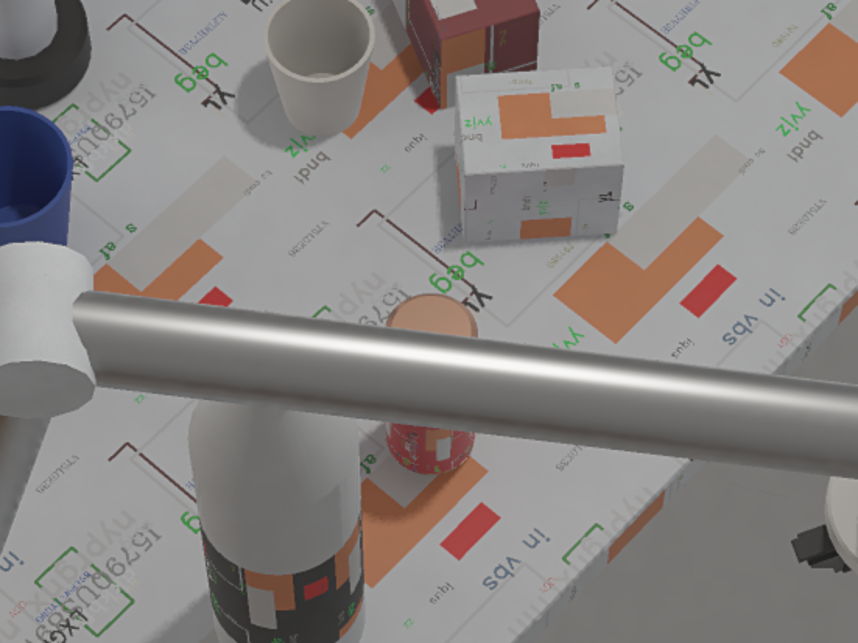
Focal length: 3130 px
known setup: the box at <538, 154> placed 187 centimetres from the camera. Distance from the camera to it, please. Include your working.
Depth = 187.0 cm (as stated)
No estimate is needed, so the answer is 187.0 cm.
